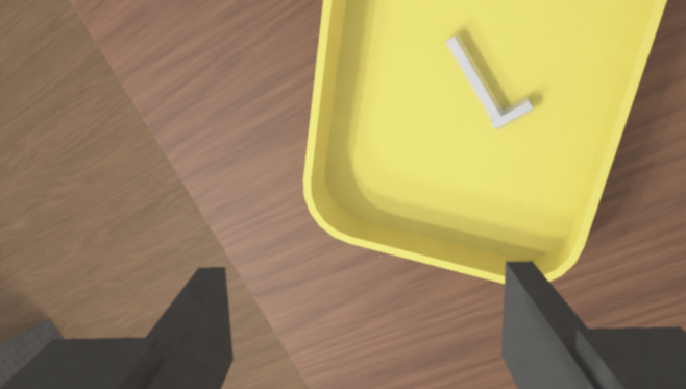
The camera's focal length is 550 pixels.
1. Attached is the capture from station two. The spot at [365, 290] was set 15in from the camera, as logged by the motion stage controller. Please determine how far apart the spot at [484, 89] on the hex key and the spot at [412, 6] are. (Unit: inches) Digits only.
2.4
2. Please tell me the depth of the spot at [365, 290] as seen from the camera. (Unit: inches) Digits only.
15
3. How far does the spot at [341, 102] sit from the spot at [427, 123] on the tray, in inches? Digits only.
2.1
